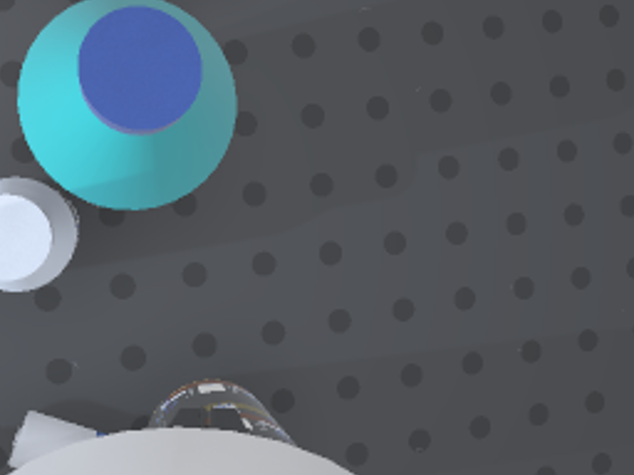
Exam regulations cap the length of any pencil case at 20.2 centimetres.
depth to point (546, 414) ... 43.3 centimetres
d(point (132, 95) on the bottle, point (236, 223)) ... 20.3 centimetres
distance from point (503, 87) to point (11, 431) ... 31.5 centimetres
